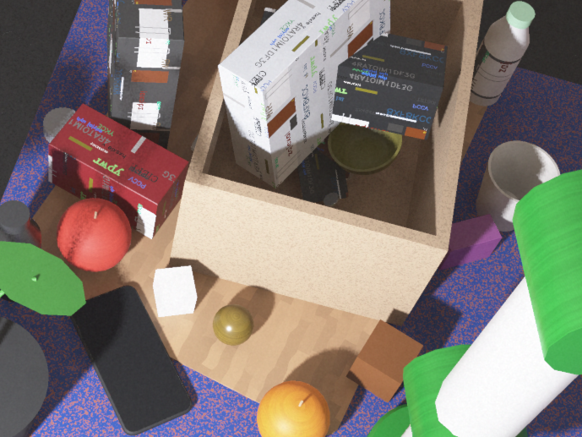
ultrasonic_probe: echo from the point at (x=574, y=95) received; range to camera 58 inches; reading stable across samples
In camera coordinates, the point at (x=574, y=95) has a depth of 58 inches.
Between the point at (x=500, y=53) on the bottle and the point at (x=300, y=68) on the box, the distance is 12.9 inches.
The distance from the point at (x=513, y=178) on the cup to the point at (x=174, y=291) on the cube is 17.2 inches.
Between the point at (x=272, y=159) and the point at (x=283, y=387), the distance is 9.2 inches.
